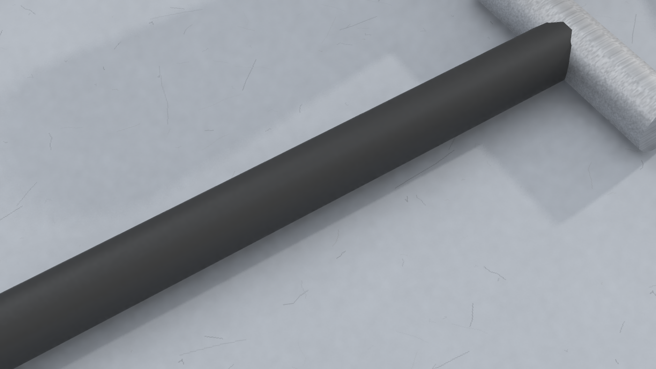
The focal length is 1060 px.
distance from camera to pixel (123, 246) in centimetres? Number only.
36.5
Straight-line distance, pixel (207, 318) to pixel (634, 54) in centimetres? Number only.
19.8
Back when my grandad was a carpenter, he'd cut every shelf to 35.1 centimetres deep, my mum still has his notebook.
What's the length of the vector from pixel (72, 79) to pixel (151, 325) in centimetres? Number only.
12.7
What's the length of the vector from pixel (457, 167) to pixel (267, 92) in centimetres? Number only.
8.6
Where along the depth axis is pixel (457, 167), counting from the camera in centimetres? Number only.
41.8
